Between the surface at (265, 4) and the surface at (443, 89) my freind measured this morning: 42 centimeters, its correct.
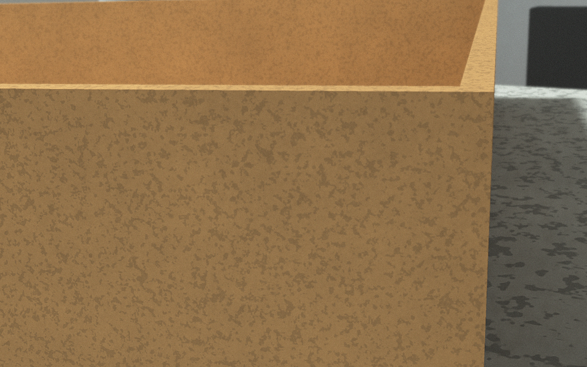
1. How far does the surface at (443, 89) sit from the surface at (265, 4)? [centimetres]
42 centimeters
